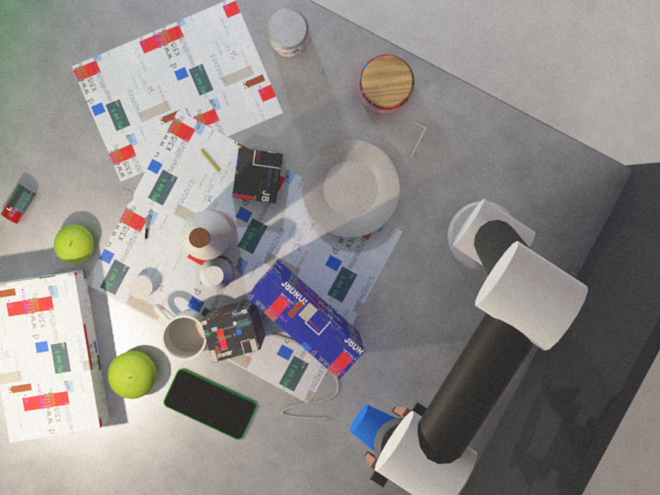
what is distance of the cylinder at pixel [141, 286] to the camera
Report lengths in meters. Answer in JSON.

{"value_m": 2.26}

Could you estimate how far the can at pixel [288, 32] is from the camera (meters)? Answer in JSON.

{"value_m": 2.16}

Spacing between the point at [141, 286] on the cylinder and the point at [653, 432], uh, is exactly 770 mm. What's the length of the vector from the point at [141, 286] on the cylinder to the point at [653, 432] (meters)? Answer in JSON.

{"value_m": 0.77}

